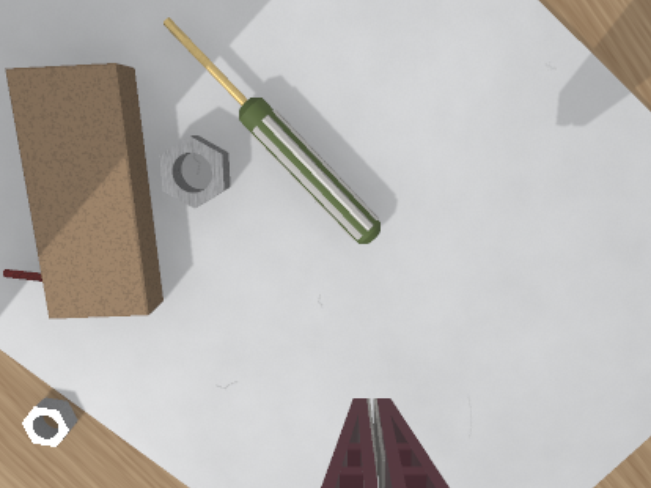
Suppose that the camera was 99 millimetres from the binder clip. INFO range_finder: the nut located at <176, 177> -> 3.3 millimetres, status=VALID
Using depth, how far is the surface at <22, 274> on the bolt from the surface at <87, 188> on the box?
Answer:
roughly 61 millimetres
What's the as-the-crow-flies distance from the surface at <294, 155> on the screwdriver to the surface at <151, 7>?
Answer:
roughly 84 millimetres
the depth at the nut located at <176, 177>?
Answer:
About 252 millimetres, going by the photo. Is 3.3 millimetres a typo?
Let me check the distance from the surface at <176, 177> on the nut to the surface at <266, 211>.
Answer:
roughly 40 millimetres
